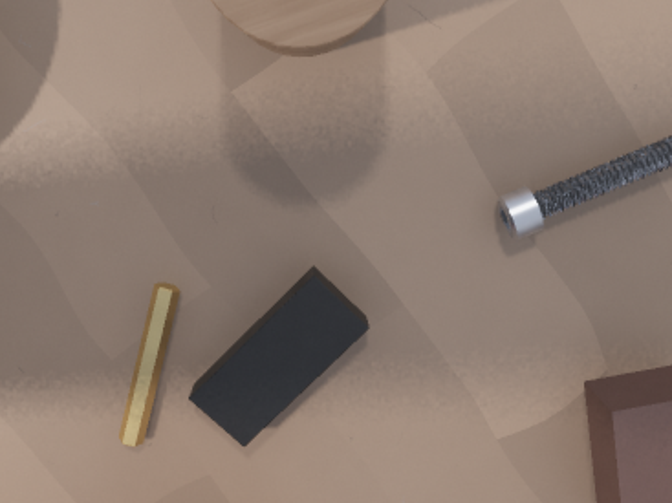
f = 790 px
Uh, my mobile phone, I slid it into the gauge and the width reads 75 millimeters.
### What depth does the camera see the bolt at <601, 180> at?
259 millimeters

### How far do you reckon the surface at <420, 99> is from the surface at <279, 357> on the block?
97 millimeters

